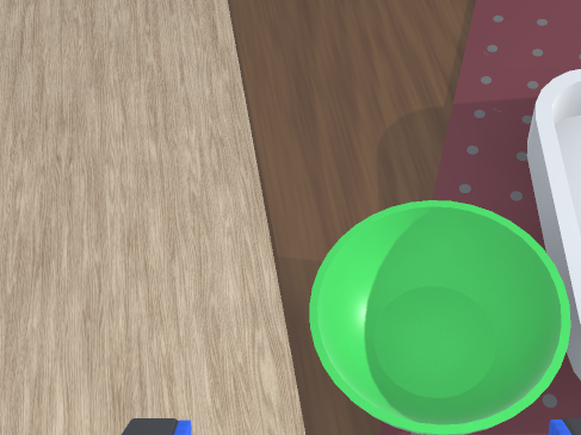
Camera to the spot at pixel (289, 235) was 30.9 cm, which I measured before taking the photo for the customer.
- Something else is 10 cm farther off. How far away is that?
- That would be 40.9 cm.
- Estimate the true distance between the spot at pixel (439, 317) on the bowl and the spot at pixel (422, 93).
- 12.6 cm
